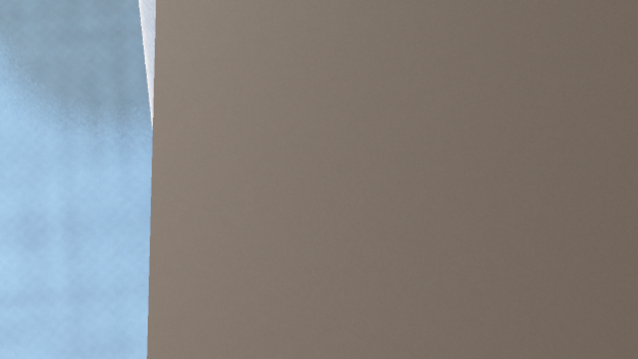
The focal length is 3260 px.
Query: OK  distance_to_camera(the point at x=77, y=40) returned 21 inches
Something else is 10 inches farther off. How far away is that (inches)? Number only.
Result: 31
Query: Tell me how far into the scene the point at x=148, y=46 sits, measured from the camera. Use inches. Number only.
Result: 13.1
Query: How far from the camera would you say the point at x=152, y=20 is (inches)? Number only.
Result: 12.9
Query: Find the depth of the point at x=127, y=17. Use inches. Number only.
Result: 21.1
